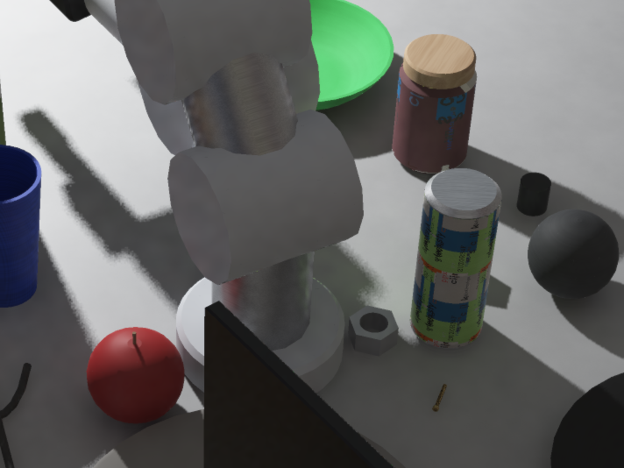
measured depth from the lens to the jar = 4.7 feet
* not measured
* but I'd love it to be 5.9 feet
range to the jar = 4.7 feet
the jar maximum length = 0.4 feet
